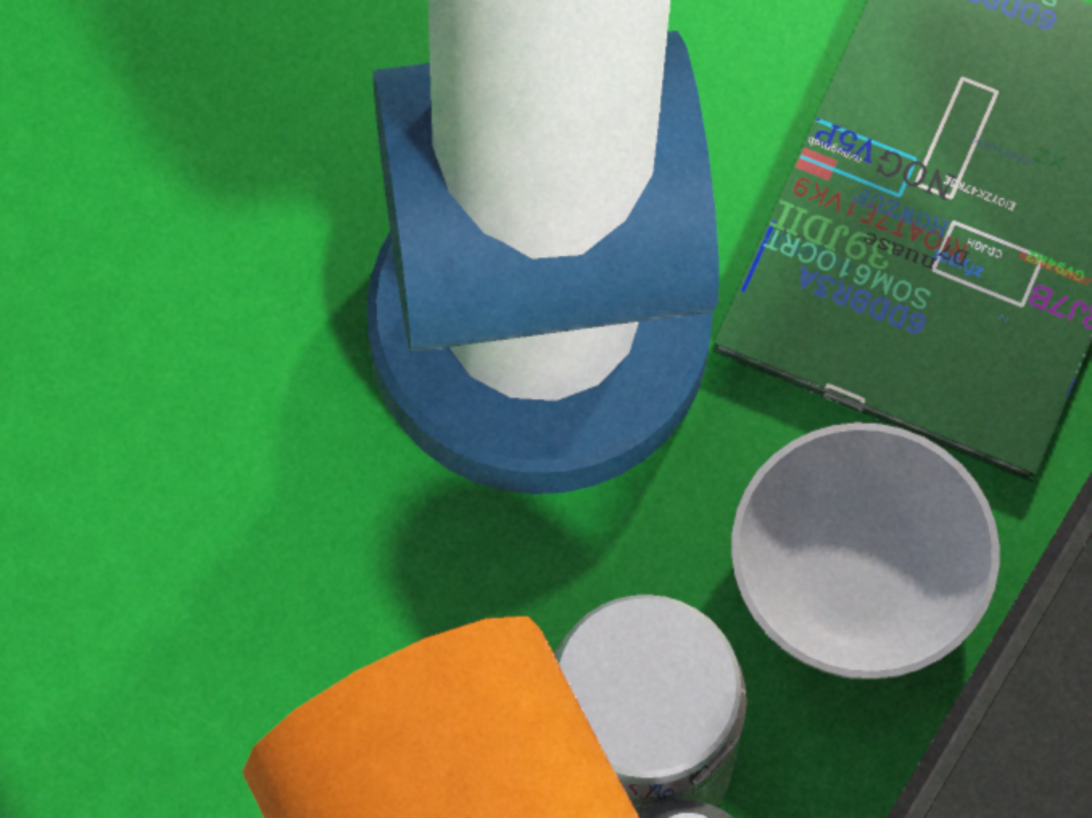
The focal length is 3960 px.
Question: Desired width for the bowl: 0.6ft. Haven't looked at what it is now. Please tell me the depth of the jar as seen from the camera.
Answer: ~4.9ft.

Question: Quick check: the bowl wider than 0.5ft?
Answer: No.

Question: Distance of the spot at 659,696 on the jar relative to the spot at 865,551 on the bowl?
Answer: ~0.5ft.

